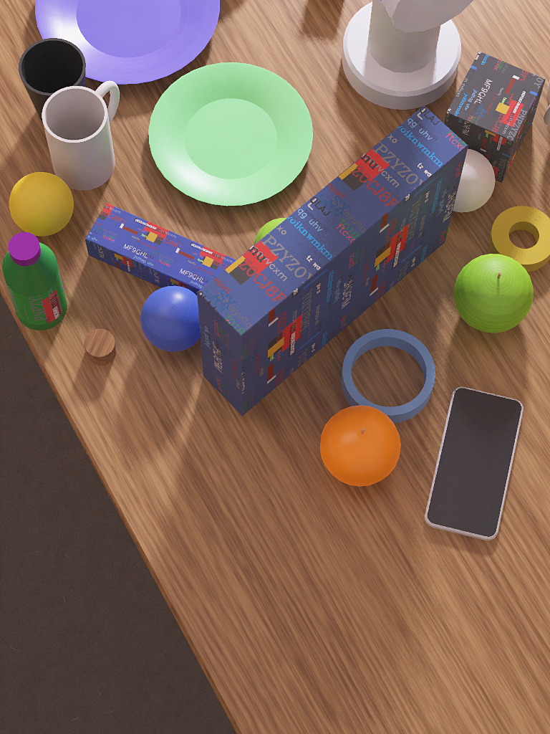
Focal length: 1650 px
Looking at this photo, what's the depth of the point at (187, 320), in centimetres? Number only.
164

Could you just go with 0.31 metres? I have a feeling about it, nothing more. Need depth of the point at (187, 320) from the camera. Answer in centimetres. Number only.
164

